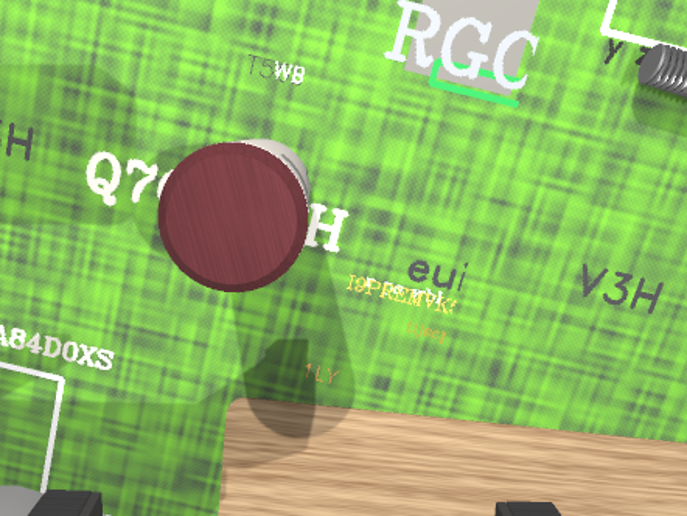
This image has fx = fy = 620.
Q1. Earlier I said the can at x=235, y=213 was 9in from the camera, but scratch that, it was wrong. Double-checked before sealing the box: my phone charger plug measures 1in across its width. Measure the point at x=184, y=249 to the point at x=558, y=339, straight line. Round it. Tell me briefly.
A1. Straight line: 10in.

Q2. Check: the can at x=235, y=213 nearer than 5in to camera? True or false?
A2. false

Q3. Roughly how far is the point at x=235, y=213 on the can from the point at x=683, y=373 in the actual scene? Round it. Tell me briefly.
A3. That's roughly 12in.

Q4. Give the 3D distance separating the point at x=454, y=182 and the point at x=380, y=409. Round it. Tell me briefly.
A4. About 5in, straight-line.

